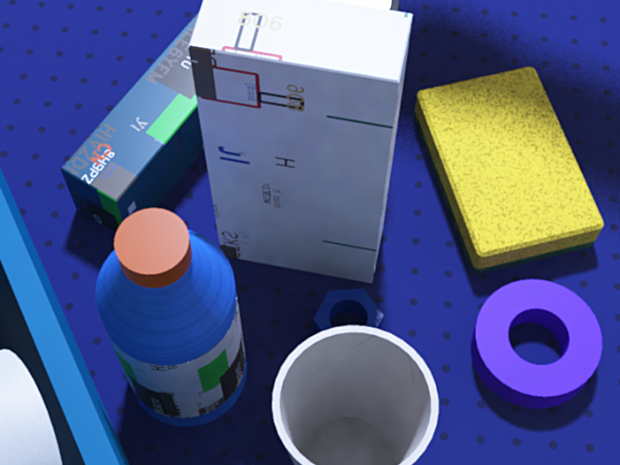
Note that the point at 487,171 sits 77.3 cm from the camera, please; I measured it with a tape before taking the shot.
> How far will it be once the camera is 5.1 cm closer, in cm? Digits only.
72.2
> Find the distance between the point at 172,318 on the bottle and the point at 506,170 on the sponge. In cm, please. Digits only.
30.8
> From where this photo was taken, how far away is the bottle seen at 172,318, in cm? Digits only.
58.2
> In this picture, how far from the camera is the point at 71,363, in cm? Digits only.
56.6
